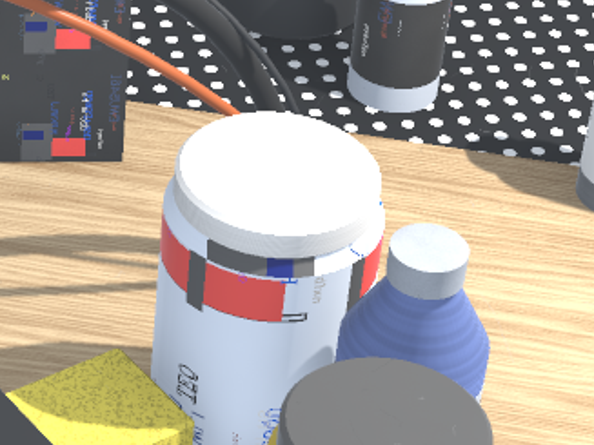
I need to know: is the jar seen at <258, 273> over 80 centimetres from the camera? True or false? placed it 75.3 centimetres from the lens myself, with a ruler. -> False.
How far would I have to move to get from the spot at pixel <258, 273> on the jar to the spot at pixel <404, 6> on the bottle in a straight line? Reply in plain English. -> Straight line: 25.9 centimetres.
